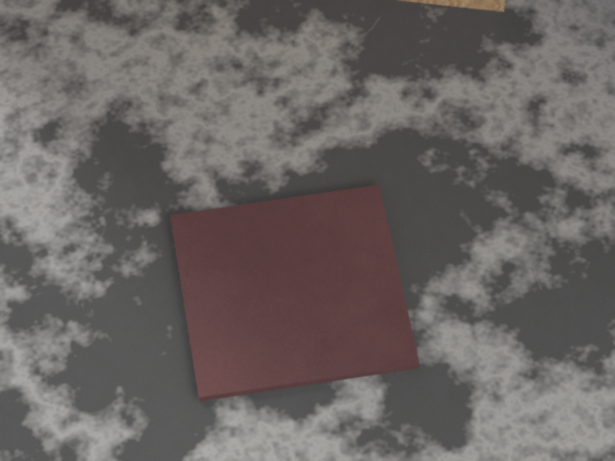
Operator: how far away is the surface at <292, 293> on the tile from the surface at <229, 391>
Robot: 44 mm
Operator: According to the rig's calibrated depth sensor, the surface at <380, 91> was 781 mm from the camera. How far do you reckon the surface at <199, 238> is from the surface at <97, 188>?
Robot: 44 mm
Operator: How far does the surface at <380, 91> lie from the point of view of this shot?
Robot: 781 mm
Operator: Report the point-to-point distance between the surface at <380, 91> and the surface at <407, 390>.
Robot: 127 mm
